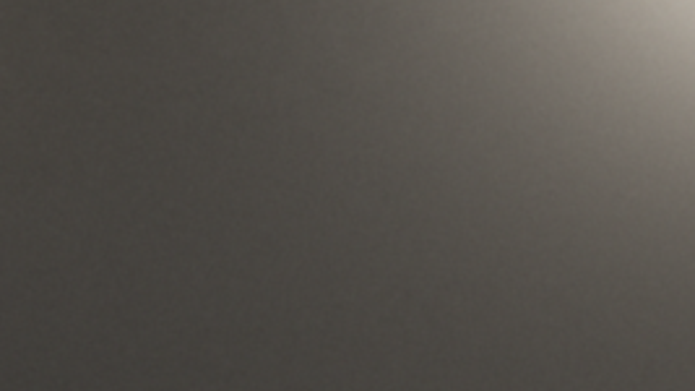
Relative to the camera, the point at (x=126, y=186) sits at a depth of 282 millimetres.
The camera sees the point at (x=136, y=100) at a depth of 278 millimetres.
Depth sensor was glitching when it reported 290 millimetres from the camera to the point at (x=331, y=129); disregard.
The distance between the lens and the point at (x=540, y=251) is 301 millimetres.
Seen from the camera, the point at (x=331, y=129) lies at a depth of 286 millimetres.
